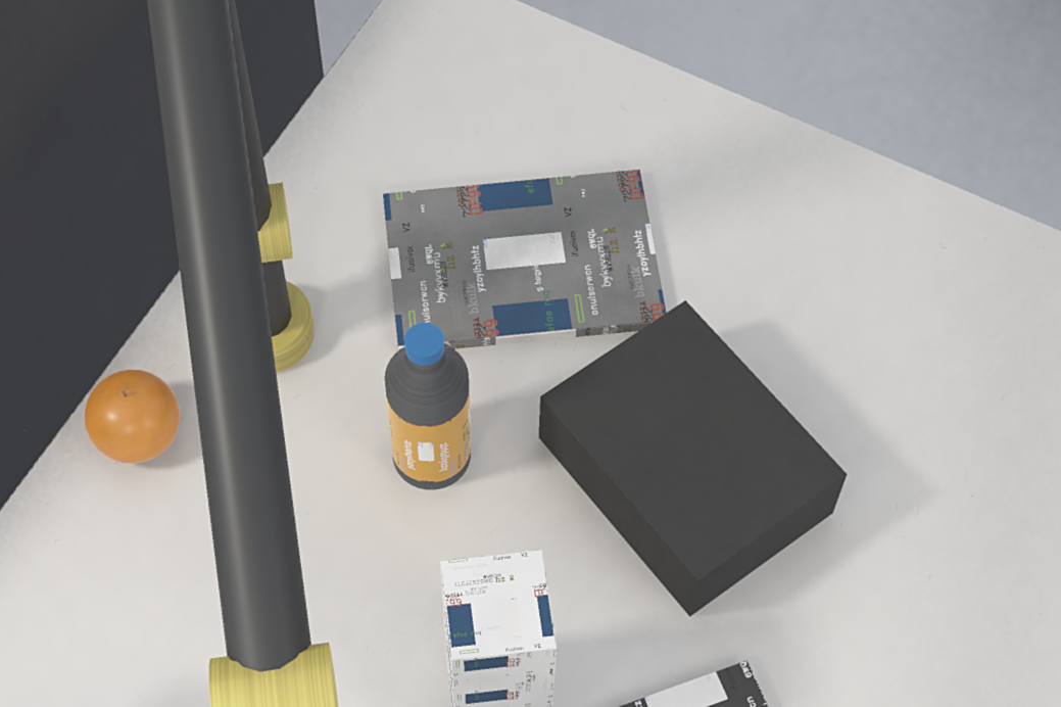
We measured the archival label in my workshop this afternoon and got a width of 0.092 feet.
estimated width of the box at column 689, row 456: 0.7 feet
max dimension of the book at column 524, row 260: 0.8 feet
